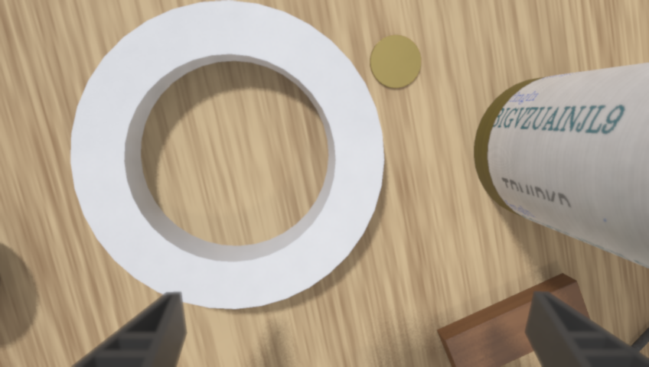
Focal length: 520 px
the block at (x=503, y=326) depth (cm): 22.2
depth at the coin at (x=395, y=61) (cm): 21.2
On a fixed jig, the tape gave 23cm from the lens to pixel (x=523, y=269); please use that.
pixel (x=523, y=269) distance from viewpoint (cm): 23
